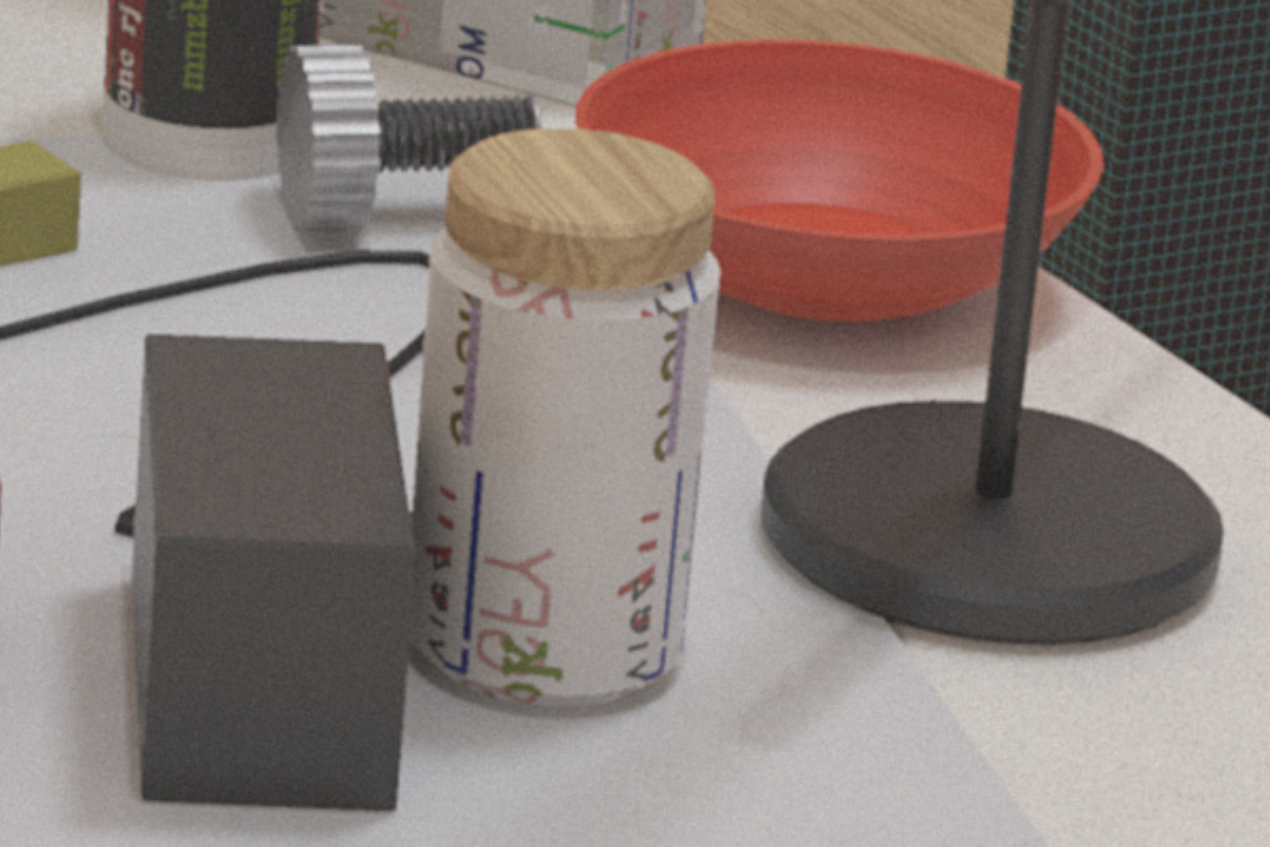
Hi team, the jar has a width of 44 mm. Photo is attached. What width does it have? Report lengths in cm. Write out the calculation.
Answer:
Actual size ≈ 4.4 cm (your figure)
No estimate is needed, so the answer is 4.4 cm.
